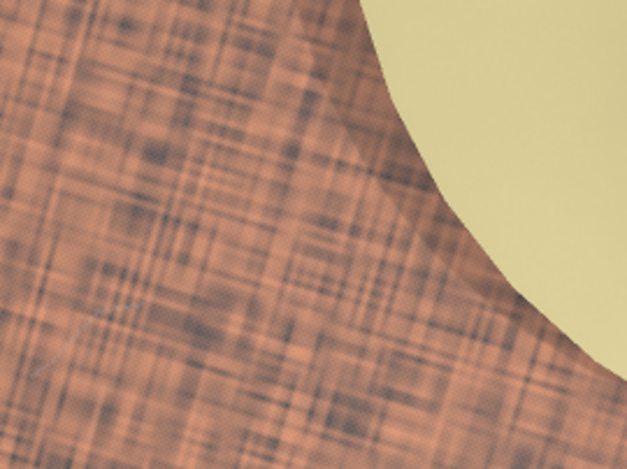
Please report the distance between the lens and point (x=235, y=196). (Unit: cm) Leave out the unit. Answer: 15.2
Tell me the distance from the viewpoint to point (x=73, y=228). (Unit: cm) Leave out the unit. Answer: 15.4
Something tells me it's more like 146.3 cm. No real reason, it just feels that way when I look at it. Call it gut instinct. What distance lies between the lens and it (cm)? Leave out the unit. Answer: 15.4
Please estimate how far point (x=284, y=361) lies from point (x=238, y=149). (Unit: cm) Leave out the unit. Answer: 3.3
